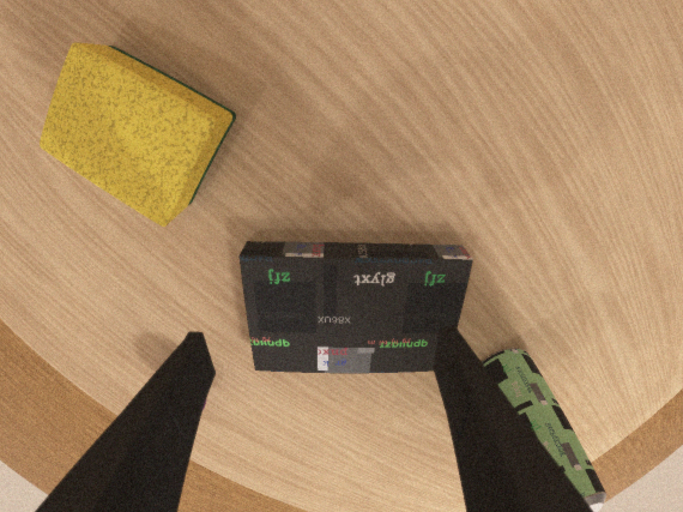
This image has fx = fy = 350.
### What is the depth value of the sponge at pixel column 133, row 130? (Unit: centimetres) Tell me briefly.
Maybe 13 cm.

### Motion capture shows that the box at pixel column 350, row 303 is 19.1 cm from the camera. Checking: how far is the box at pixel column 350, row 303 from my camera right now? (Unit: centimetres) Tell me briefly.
Depth: 19.1 cm.

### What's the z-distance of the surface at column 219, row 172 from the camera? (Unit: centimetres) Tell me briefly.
That's 17.7 cm.

